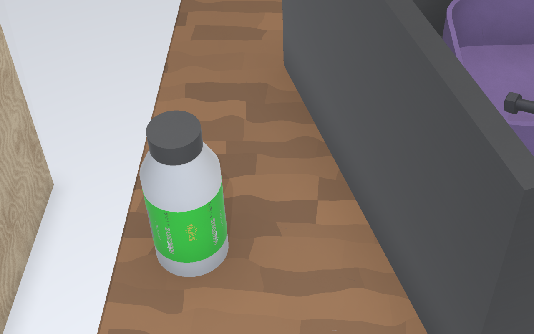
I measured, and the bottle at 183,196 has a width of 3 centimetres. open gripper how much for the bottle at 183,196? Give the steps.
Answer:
Actual span ≈ 3.0 cm (from the question)
No estimate is needed, so the answer is 3.0 cm.
